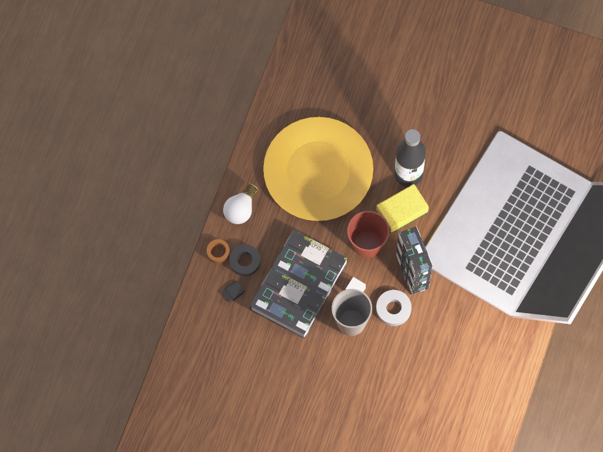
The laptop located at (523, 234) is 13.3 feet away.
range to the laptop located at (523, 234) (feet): 13.3
